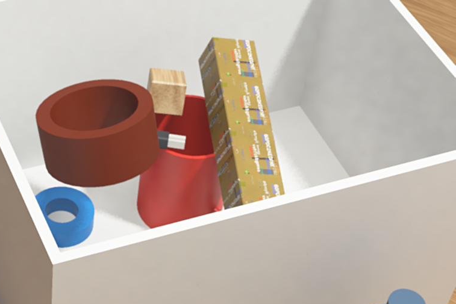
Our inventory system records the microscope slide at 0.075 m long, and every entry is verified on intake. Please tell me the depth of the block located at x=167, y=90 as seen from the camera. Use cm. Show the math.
Actual size ≈ 3.4 cm
Opposite edges: (147, 89), (184, 93)
Size in pixels = √((184 - 147)² + (93 - 89)²) = 37 px
Focal length ≈ 1140 px
Distance from the camera = focal length · actual size / size in pixels = 1140 · 3.4 / 37 = 104.8 cm
